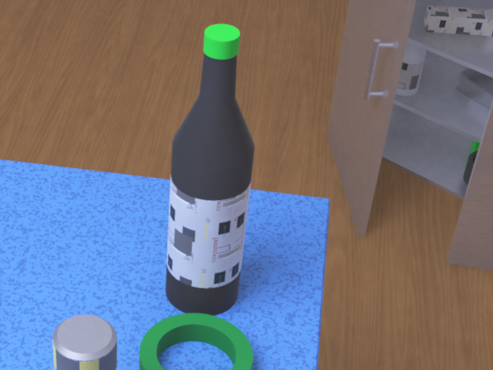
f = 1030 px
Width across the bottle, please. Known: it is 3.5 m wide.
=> I think there's been a mix-up: it looks like 0.074 m, not 3.5 m.
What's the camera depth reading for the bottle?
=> ~0.934 m
